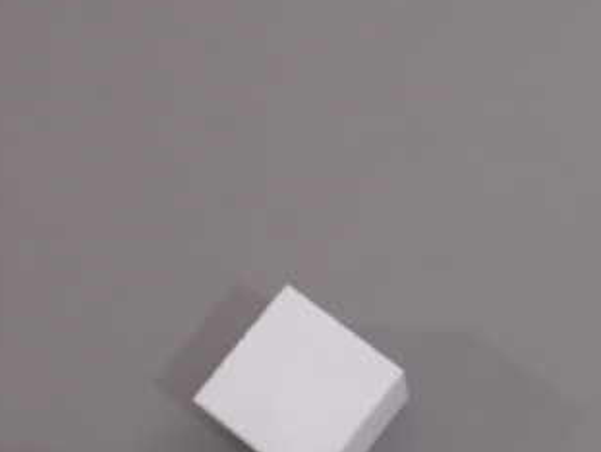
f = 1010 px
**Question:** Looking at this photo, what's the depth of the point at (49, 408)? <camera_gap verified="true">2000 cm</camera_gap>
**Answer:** It looks closer to 26.7 cm, so I'd double-check that 2000 cm.

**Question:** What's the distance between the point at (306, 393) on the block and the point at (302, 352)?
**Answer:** 0.9 cm

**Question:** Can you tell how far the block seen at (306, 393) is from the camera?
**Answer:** 22.5 cm

